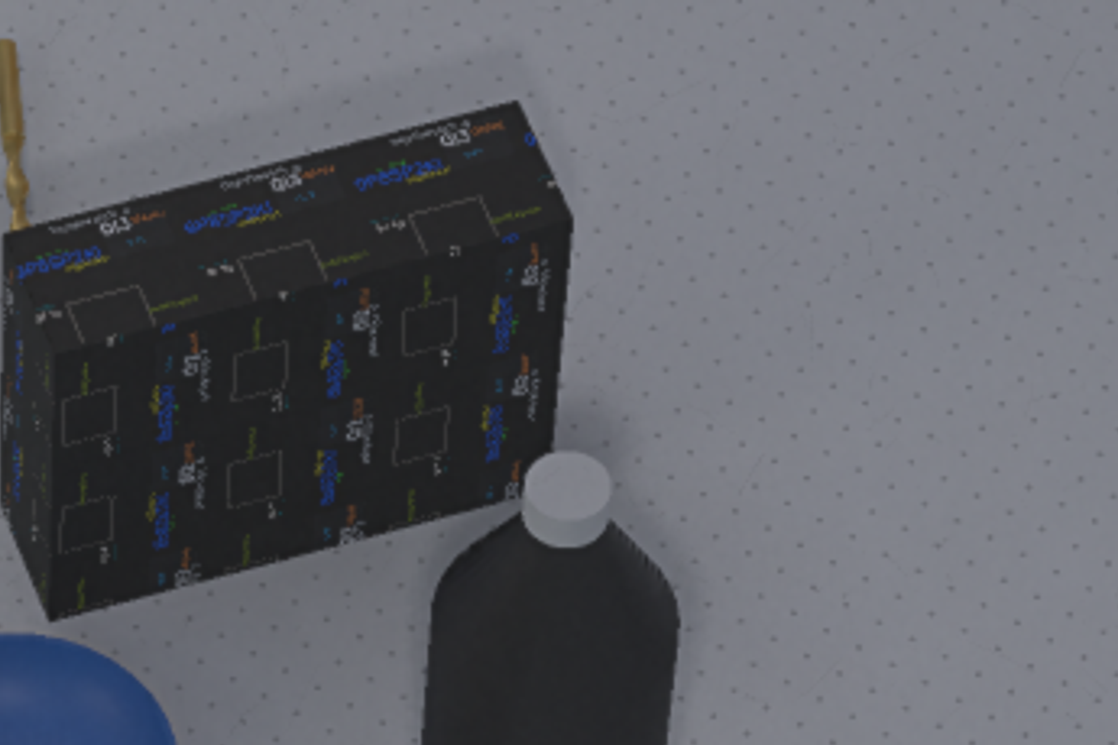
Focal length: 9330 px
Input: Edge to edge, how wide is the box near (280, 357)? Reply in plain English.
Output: It's about 0.22 meters across.
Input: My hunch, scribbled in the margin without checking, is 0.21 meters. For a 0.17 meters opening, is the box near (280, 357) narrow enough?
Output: nope
